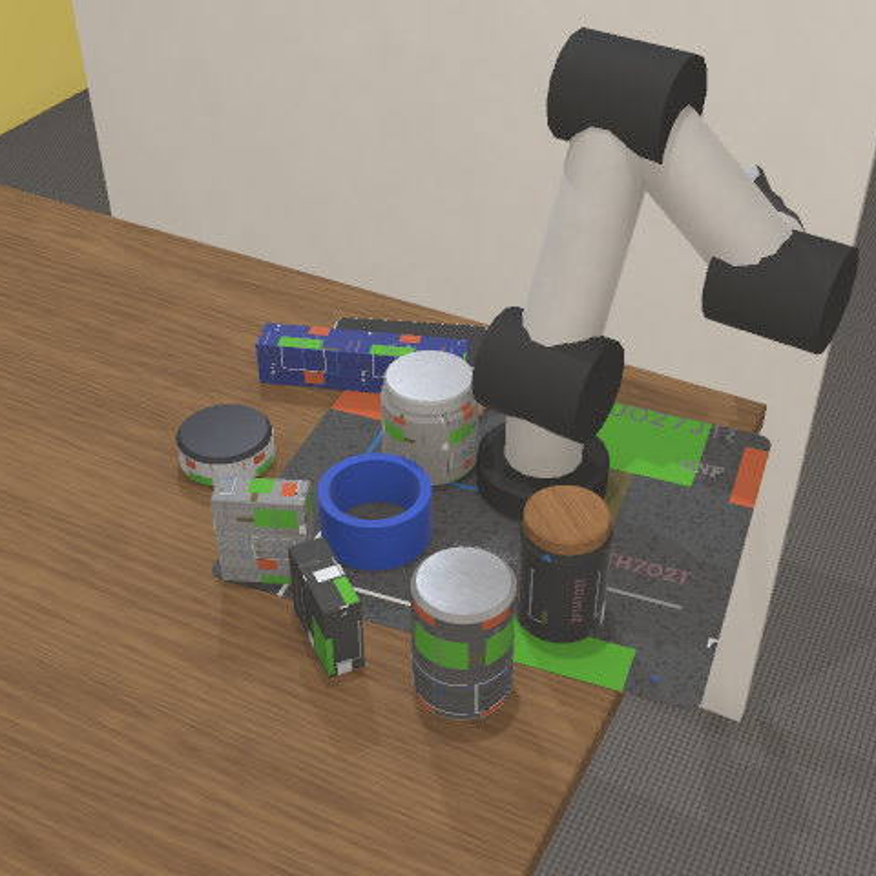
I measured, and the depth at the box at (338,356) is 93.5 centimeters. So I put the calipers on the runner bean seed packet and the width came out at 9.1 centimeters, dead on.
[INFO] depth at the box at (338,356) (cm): 93.5
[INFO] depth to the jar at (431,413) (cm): 82.7
